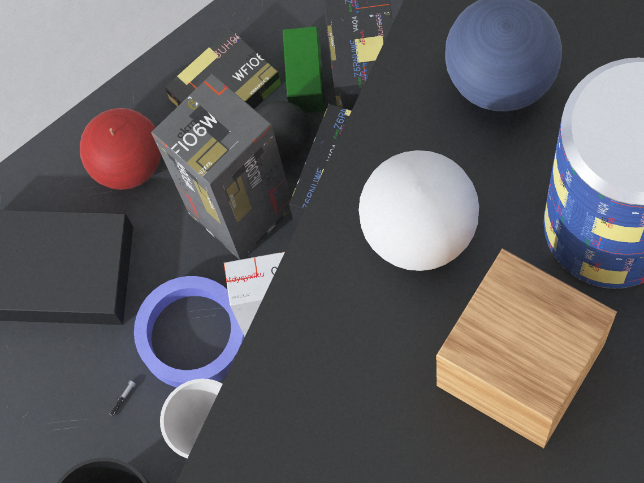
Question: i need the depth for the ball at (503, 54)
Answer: It's about 70.5 cm away.

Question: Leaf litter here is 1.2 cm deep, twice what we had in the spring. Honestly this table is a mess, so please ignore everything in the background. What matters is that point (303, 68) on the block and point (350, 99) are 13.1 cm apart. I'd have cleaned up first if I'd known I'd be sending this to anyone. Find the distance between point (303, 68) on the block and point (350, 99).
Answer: 13.1 cm

